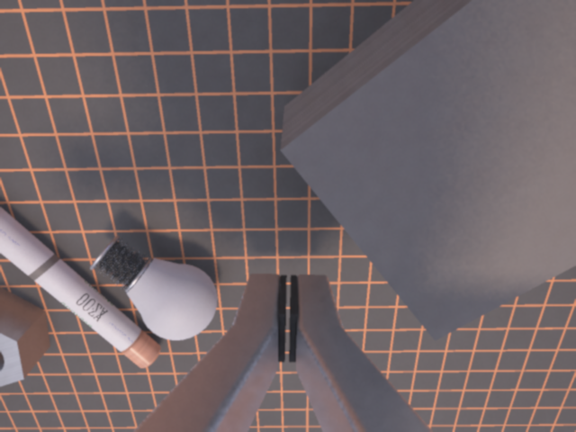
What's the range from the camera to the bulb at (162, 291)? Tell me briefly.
Somewhere near 11.6 cm.
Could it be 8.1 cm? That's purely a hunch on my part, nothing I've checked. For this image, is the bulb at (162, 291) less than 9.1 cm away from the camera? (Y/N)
N
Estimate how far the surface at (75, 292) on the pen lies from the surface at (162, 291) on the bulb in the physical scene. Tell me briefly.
approx 3.9 cm
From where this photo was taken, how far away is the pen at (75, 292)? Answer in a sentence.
It's about 13.1 cm away.
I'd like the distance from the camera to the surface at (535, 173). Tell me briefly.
Around 6.5 cm.
